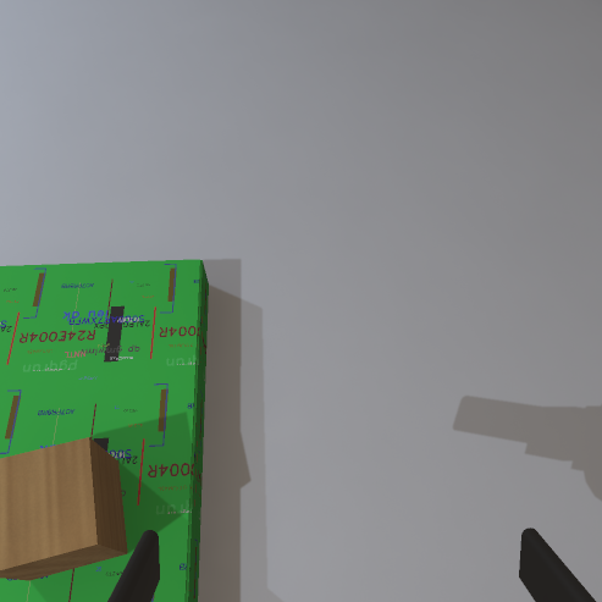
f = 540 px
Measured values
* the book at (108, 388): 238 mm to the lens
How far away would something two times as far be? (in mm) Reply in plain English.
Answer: That comes to 476 mm.
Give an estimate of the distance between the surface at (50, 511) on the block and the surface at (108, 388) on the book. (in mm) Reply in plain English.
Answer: It comes to 67 mm.
